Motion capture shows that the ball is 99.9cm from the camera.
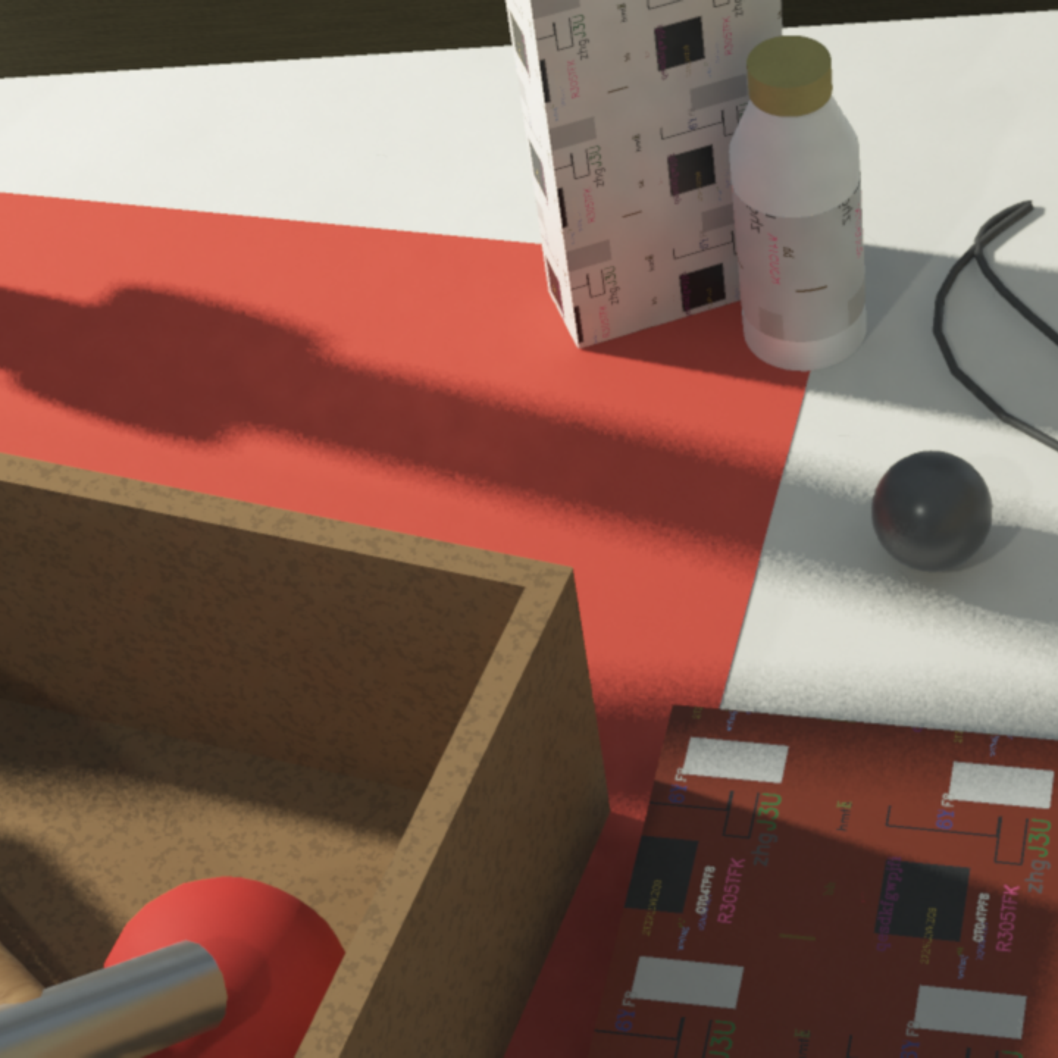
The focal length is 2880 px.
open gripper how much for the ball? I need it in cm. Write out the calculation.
Depth ~ 99.9 cm (as stated)
Edges: (872, 510), (992, 510)
Span in the image = 992 - 872 = 120 px
True span = depth * span in the image / focal length = 99.9 * 120 / 2880 = 4.2 cm
